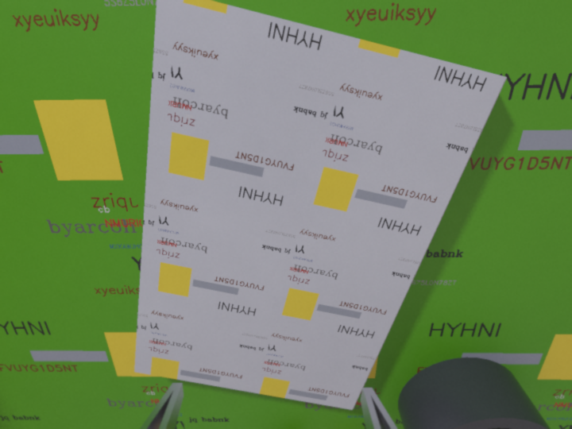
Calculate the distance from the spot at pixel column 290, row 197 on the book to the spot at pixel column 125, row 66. Approximately 0.11 m.
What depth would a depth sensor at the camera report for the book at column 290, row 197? Estimated at 0.191 m.
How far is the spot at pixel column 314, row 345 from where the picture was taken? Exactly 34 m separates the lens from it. Roughly 0.236 m. The 34 m figure must have the wrong number or unit.
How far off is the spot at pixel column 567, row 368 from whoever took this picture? Depth: 0.263 m.
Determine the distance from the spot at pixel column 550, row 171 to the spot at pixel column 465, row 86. roughly 0.083 m
